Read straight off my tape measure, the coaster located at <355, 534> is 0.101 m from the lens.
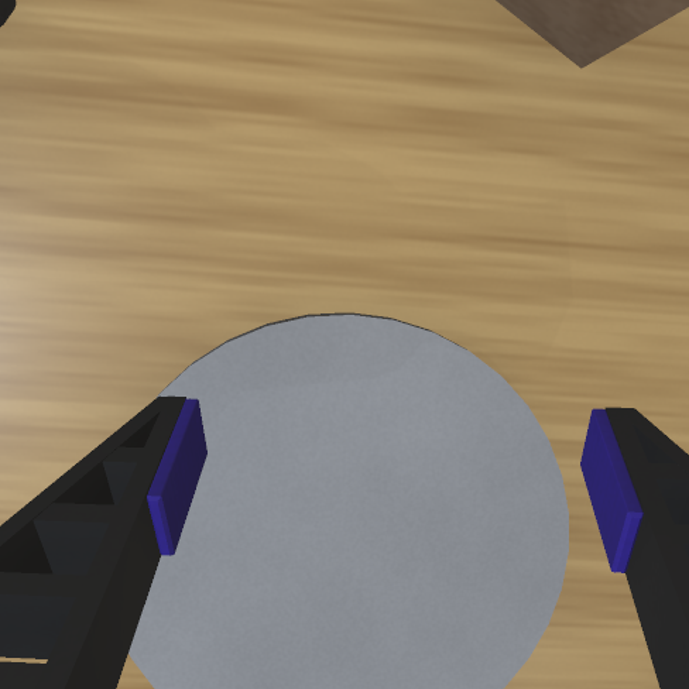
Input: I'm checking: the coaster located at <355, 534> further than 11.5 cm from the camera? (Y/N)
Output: N.
